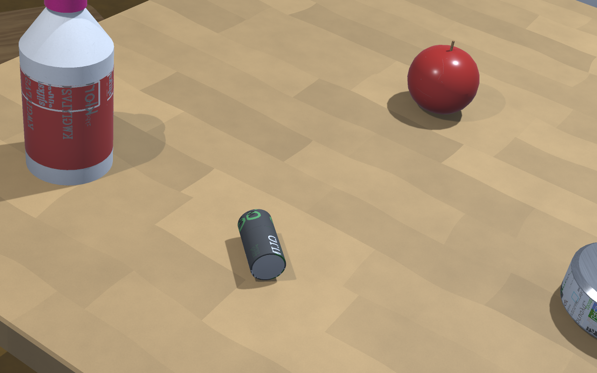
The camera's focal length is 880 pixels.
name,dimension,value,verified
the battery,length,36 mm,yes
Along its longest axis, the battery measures 36 mm.
